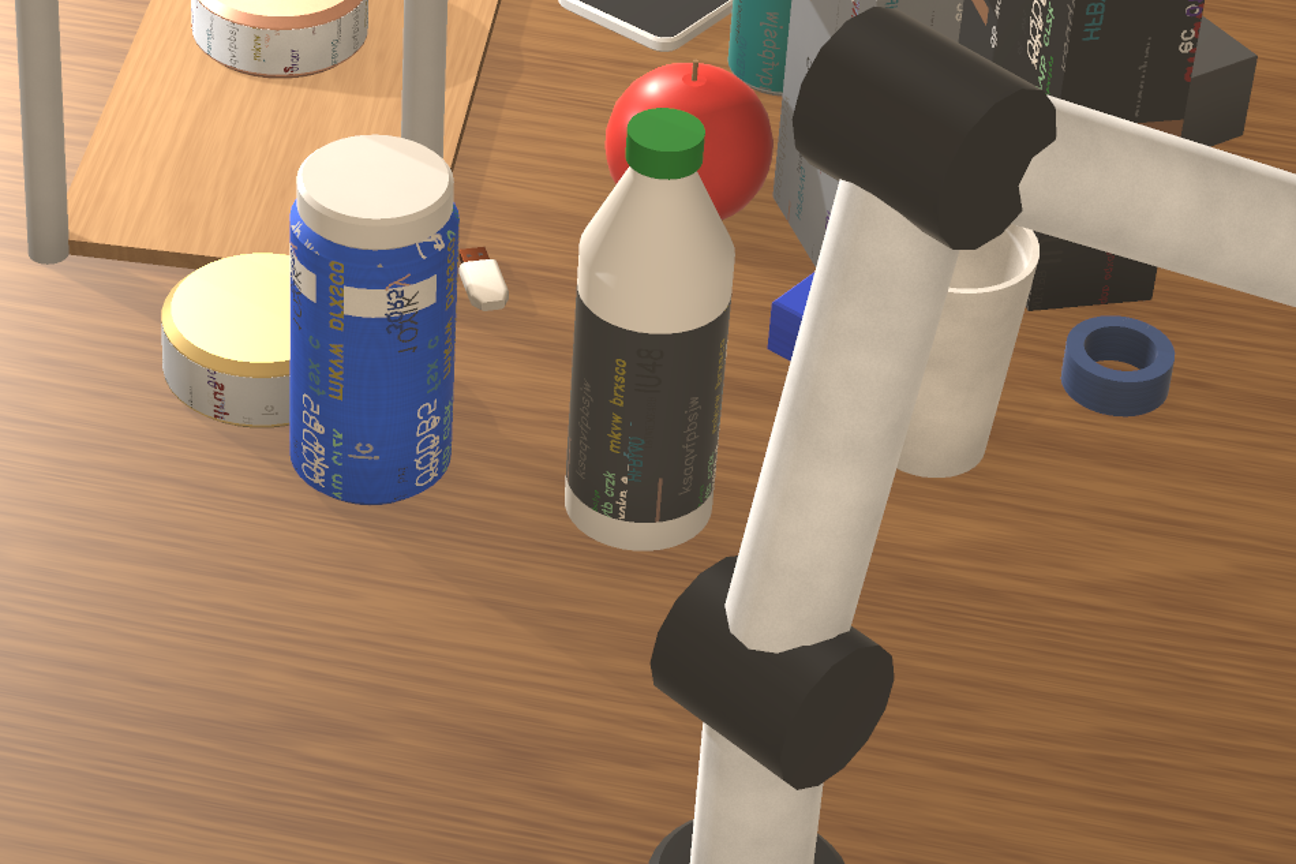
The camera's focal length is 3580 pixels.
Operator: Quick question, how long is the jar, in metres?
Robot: 0.15 meters.
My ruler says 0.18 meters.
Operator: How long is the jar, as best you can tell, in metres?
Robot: 0.18 meters.
